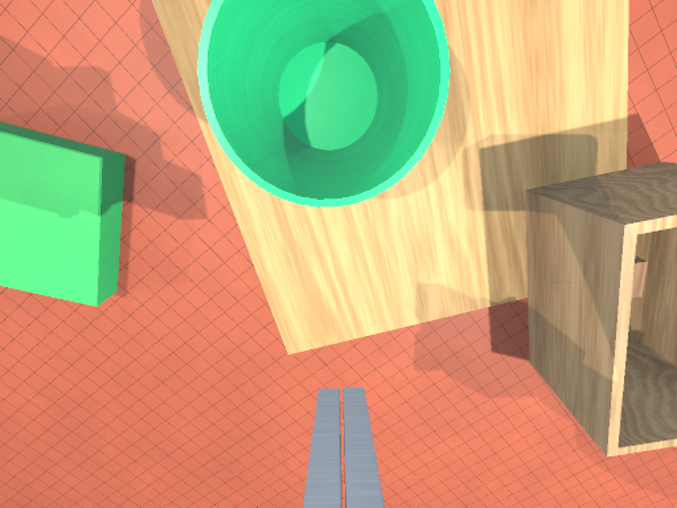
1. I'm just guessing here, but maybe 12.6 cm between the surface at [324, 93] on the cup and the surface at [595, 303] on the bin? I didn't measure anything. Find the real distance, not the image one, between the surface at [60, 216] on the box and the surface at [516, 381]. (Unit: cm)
approximately 31.2 cm
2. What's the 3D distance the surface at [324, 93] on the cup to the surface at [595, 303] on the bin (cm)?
approximately 16.9 cm
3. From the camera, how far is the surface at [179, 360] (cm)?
approximately 25.1 cm
